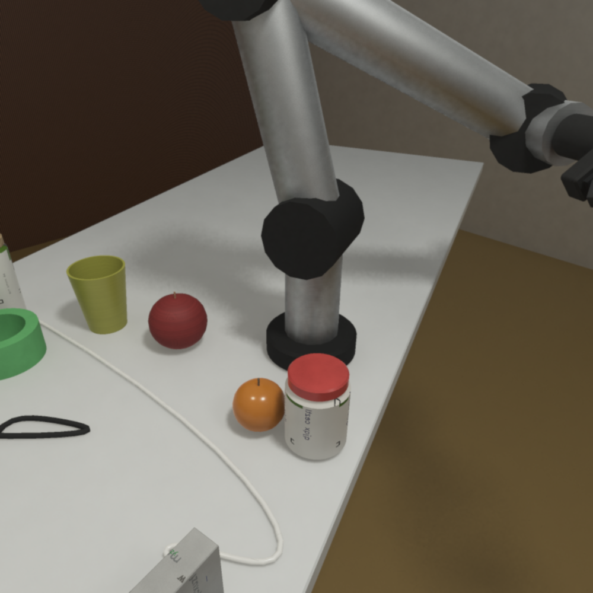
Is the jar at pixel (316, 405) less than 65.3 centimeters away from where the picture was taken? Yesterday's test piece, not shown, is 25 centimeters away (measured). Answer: Yes
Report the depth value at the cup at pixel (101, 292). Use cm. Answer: 70.1 centimeters
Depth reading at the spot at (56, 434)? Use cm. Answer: 56.1 centimeters
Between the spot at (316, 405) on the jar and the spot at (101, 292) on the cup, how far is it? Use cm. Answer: 38 centimeters
